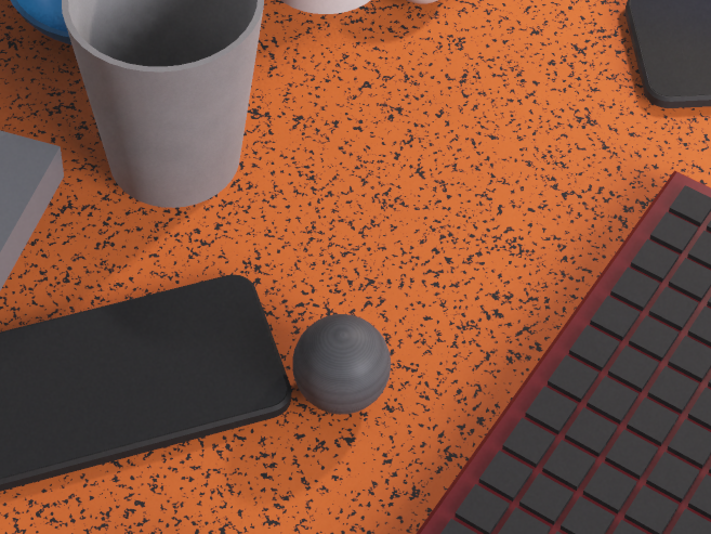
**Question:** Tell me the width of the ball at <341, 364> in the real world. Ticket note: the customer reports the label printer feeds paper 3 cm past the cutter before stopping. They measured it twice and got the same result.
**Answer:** The ball at <341, 364> has a width of 4.1 cm.

